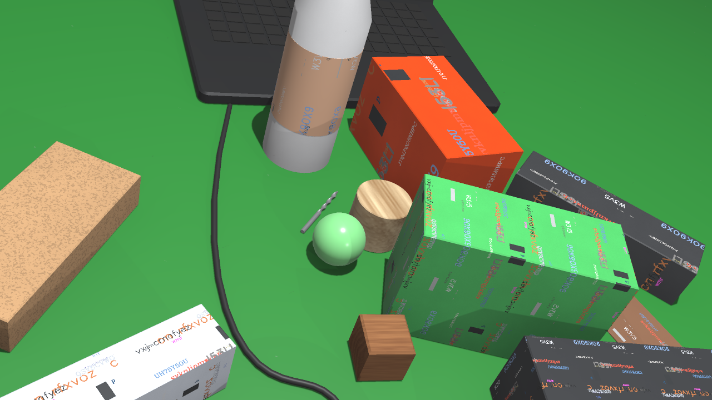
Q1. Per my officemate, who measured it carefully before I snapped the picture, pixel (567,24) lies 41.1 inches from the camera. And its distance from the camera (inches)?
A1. 41.1 inches

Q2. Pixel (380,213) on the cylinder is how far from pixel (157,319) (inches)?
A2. about 7.3 inches

